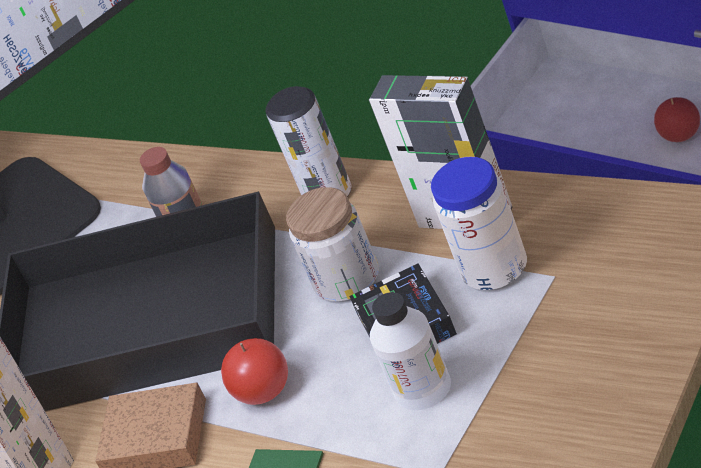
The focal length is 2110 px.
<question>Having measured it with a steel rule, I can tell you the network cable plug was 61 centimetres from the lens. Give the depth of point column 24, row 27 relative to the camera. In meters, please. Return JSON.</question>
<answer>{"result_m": 2.27}</answer>
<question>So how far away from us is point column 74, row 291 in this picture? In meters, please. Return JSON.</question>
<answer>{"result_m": 2.25}</answer>
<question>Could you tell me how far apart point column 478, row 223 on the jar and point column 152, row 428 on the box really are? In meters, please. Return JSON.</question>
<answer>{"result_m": 0.37}</answer>
